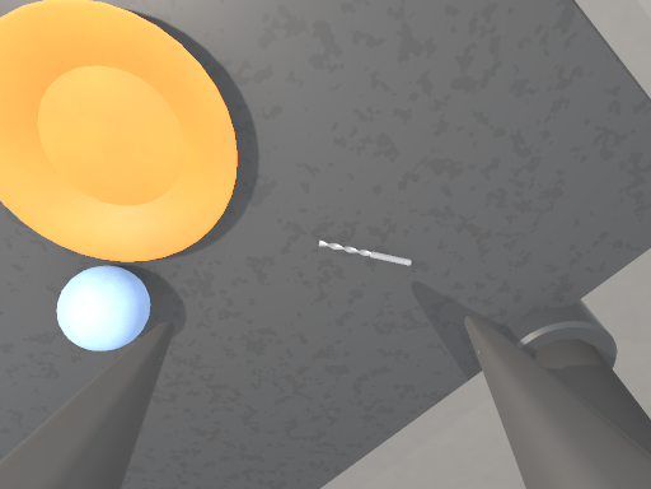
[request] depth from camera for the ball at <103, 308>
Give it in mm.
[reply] In camera coordinates, the ball at <103, 308> has a depth of 286 millimeters.
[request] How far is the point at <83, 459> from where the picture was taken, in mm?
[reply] The z-distance from the camera to the point at <83, 459> is 100 millimeters.
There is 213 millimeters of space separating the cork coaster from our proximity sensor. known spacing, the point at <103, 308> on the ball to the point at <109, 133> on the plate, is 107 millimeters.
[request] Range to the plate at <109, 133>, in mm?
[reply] The plate at <109, 133> has a depth from the camera of 278 millimeters.
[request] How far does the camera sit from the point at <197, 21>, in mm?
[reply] The depth at the point at <197, 21> is 252 millimeters.
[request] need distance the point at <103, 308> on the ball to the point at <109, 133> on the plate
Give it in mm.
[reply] The vector from the point at <103, 308> on the ball to the point at <109, 133> on the plate has a length of 107 millimeters.
